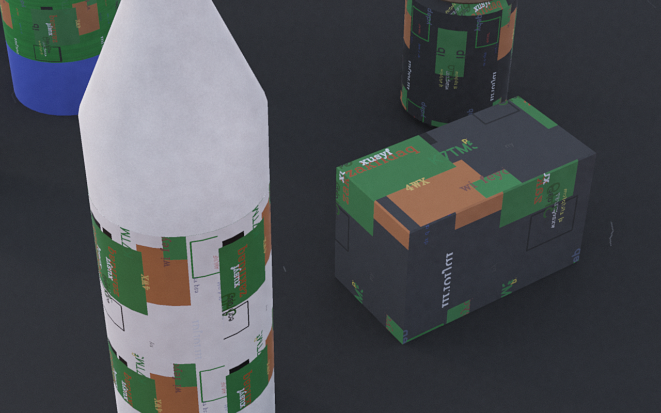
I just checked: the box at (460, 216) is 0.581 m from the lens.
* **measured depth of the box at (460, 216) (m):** 0.581
